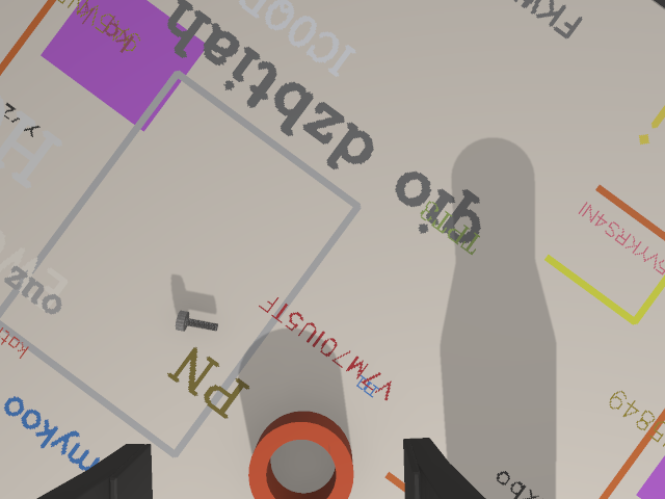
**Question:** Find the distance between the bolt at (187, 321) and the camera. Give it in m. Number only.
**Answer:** 0.281

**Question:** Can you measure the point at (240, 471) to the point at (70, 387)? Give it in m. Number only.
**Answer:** 0.093

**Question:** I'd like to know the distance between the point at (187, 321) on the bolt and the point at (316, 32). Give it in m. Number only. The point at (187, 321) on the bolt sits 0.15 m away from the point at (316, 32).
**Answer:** 0.15

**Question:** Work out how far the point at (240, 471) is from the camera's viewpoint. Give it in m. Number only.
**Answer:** 0.278

